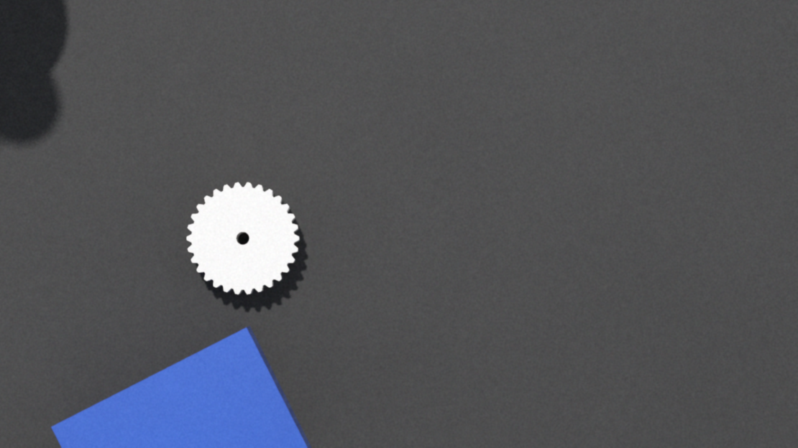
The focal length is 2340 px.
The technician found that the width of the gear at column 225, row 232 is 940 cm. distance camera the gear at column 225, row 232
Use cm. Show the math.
940 cm can't be right, so I'll go by the picture.
True span ≈ 4.6 cm
Edges: (187, 238), (298, 238)
Span in the image = 298 - 187 = 111 px
Distance from the camera = focal length * true span / span in the image = 2340 * 4.6 / 111 = 97.0 cm
